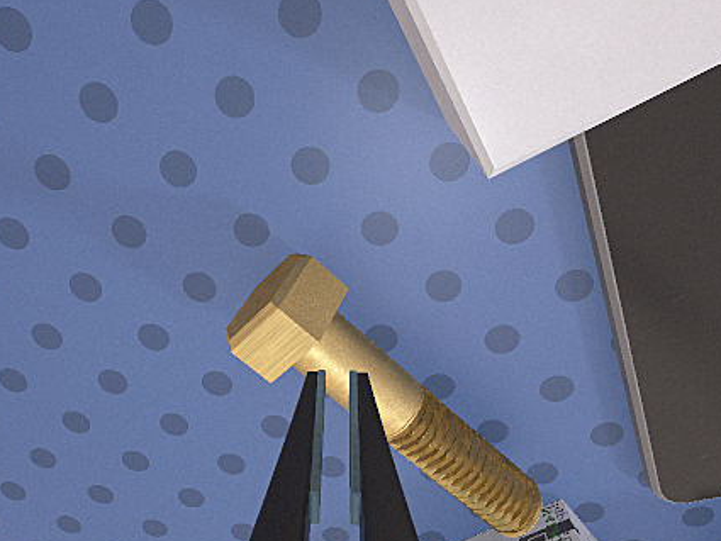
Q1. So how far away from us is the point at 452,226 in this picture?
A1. 13.7cm

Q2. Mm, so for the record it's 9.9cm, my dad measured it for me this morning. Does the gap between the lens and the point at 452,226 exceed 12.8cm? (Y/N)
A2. N

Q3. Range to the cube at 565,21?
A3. 4.8cm

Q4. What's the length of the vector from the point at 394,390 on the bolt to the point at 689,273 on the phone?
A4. 6cm

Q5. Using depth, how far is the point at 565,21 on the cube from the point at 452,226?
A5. 5.3cm

